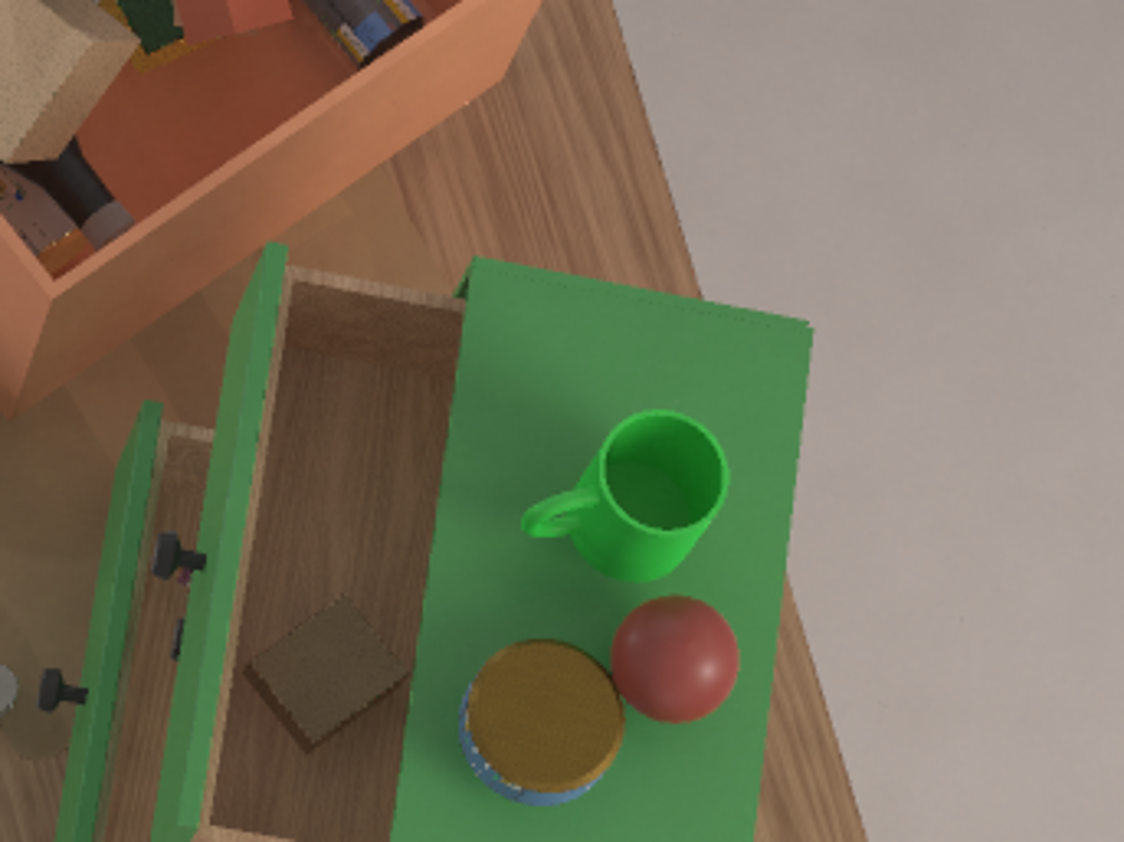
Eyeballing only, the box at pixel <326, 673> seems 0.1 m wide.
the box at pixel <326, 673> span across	0.07 m.
